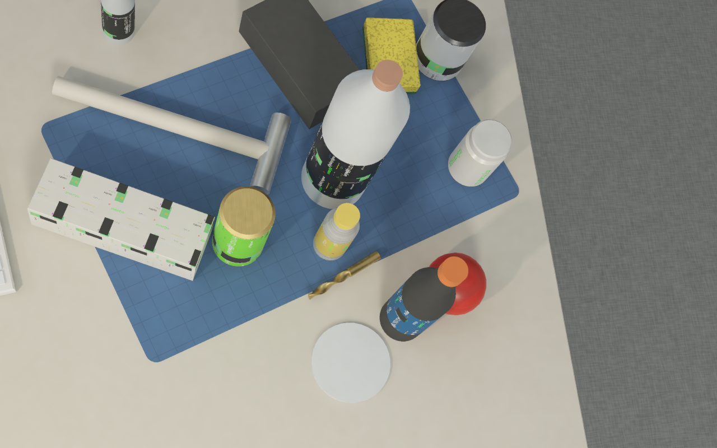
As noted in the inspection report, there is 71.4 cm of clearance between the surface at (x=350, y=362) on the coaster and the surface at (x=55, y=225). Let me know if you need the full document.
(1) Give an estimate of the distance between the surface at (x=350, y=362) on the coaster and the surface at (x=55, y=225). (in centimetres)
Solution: 71.4 cm
